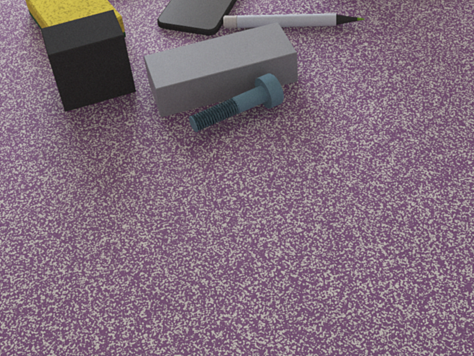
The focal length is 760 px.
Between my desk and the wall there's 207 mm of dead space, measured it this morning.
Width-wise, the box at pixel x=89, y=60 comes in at 70 mm.
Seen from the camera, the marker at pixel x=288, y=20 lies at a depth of 784 mm.
